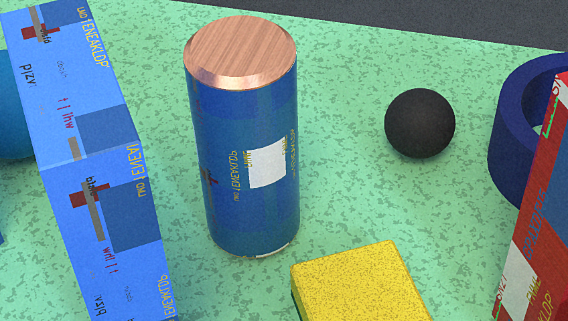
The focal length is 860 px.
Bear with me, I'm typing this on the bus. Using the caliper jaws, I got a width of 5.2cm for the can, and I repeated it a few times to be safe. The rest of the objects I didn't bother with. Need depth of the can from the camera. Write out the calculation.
Physical size ~ 5.2 cm, as given
Opposite edges: (195, 138), (297, 135)
Apparent size = sqrt((297 - 195)**2 + (138 - 135)**2) = 102 px
Distance = focal length * physical size / apparent size = 860 * 5.2 / 102 = 43.8 cm
